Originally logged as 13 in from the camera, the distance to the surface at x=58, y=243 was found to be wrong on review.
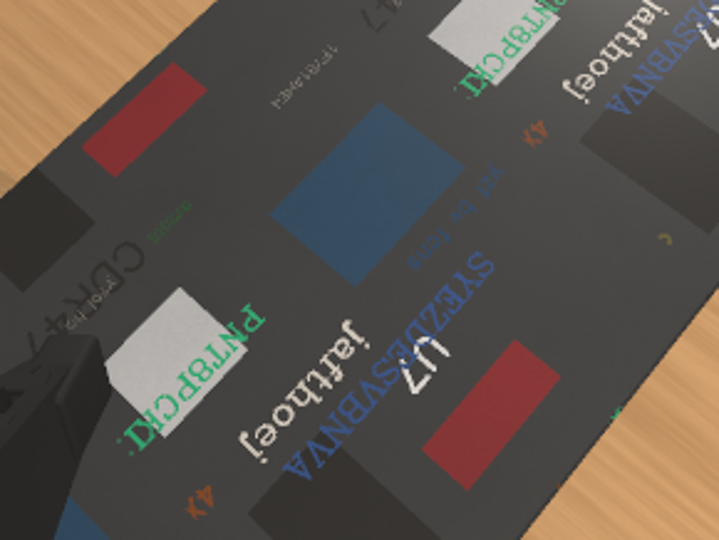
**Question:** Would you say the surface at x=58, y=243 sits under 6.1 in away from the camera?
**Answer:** no

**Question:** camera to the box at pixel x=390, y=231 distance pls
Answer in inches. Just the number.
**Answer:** 7.1

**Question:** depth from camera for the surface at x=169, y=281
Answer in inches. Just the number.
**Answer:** 7.3

